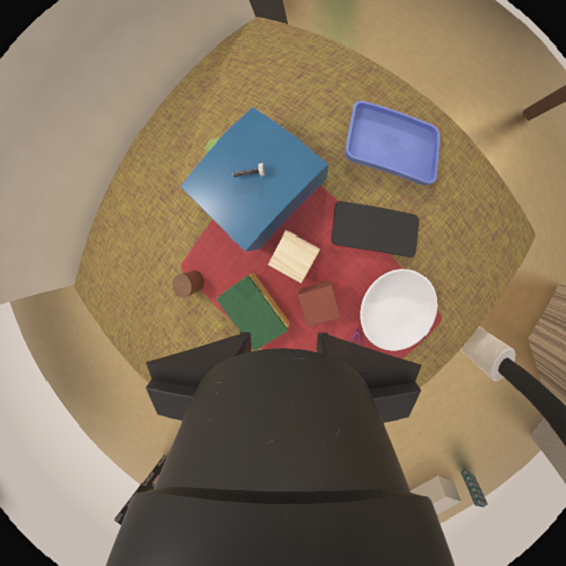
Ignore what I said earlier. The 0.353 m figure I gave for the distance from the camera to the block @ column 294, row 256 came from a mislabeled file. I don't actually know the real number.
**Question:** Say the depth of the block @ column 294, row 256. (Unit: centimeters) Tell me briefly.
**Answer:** Maybe 32 centimeters.

